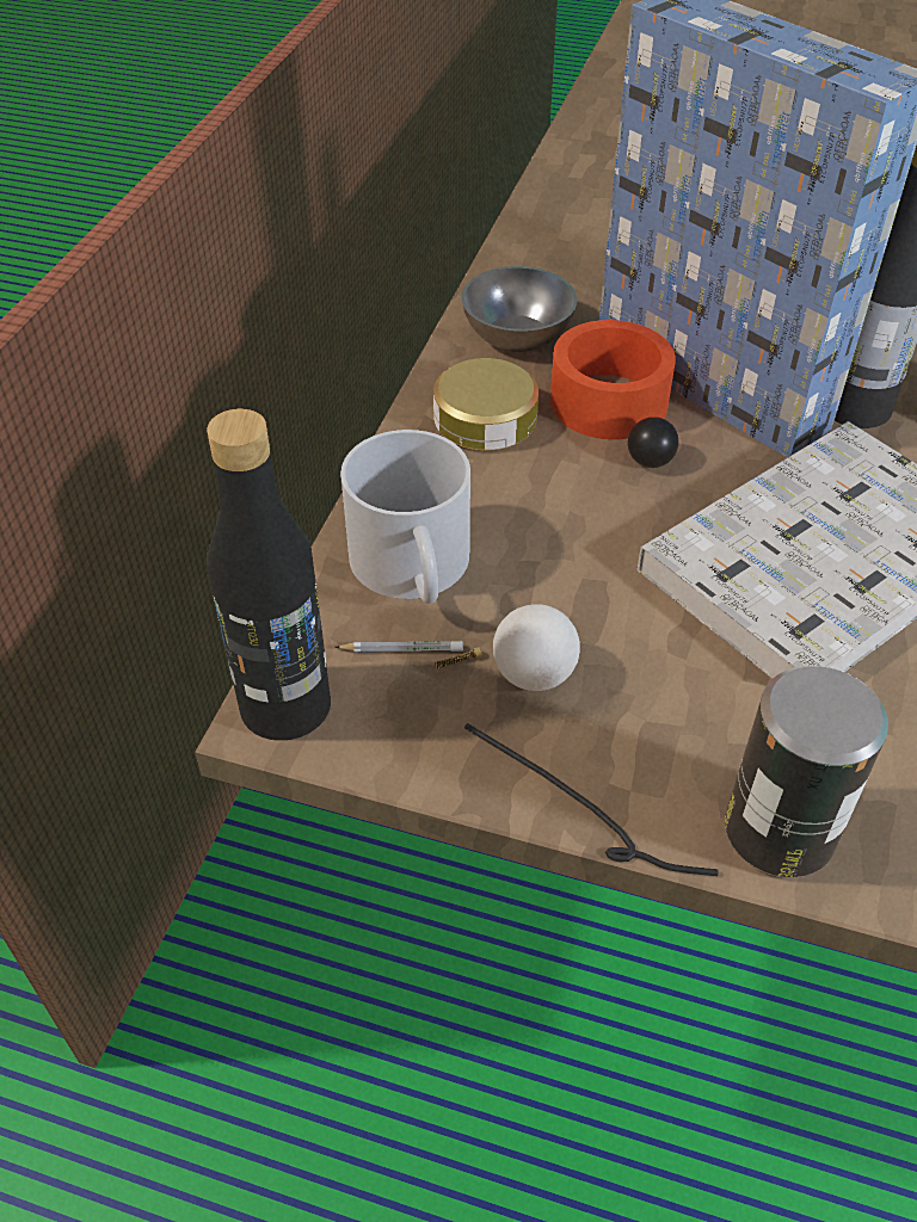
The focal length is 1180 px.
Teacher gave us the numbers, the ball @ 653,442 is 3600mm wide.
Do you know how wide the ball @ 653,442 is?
It looks closer to 38mm, so I'd double-check that 3600mm.
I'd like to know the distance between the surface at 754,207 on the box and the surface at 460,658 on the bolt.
387mm
